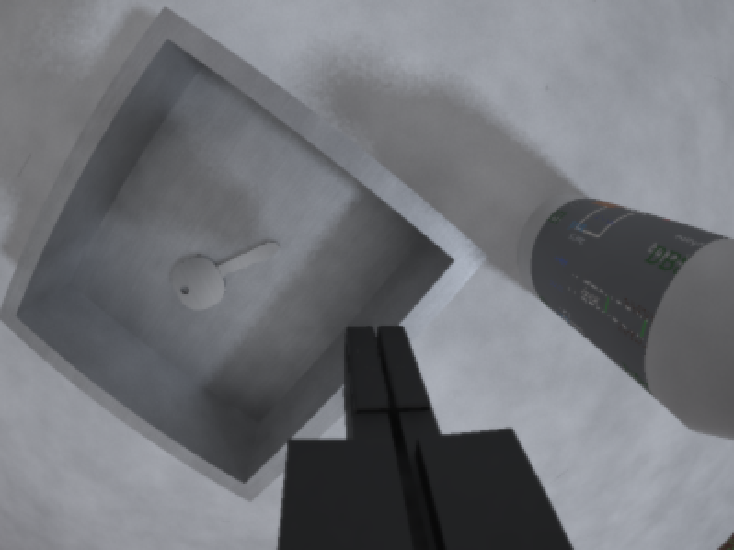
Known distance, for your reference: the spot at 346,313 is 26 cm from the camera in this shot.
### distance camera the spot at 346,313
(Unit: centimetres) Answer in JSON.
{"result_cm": 26}

